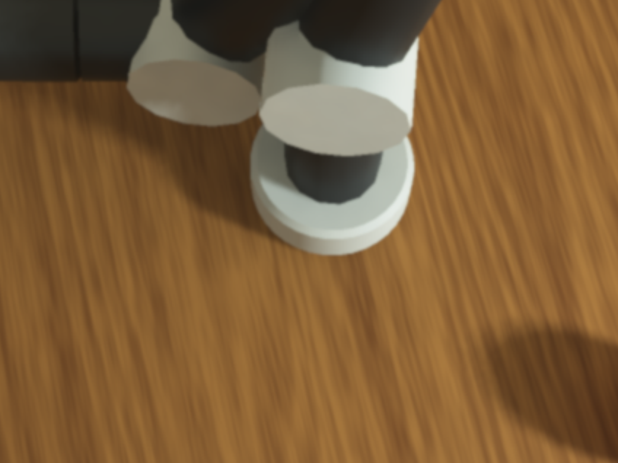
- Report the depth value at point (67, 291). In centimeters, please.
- 79 cm
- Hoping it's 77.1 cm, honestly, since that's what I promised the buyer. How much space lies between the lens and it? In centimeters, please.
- 79 cm
